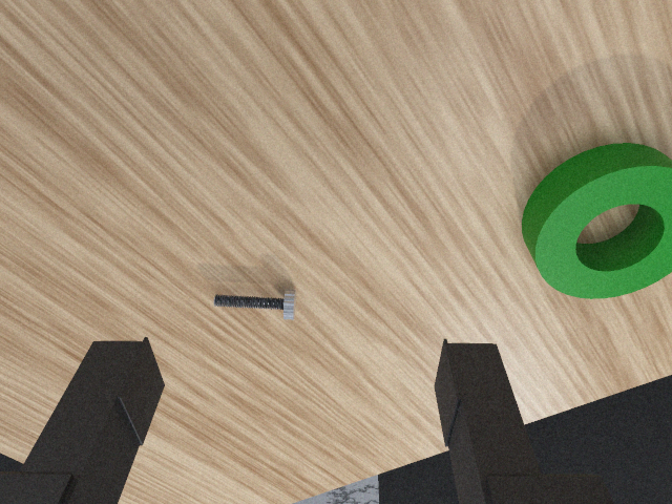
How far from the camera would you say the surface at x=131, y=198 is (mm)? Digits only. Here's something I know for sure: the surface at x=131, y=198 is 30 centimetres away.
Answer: 300
